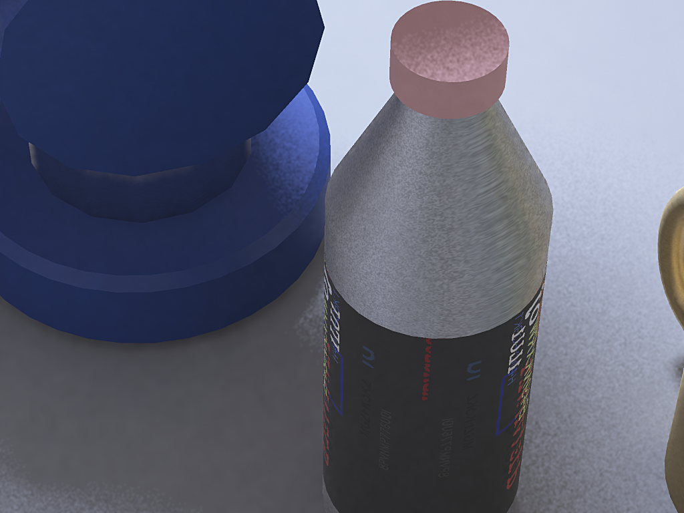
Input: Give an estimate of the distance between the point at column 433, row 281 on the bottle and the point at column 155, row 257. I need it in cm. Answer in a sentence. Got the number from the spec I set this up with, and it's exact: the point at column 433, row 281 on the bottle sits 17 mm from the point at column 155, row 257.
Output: 17 mm can't be right. It looks like about 17.1 cm.
